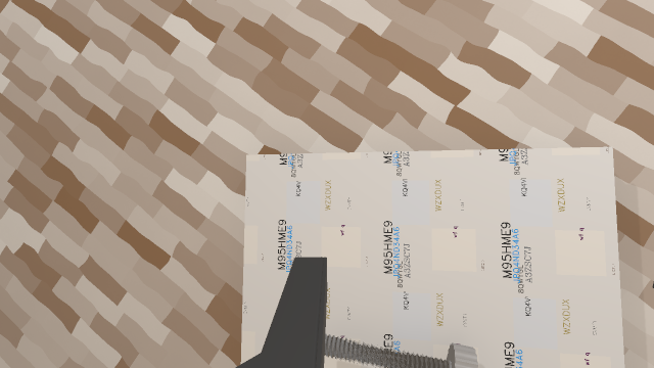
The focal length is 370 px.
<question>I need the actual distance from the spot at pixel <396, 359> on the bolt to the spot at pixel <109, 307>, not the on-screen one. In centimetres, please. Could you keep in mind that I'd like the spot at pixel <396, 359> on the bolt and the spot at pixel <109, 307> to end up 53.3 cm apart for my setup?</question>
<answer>16.7</answer>
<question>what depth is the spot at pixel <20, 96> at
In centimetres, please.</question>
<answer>24.3</answer>
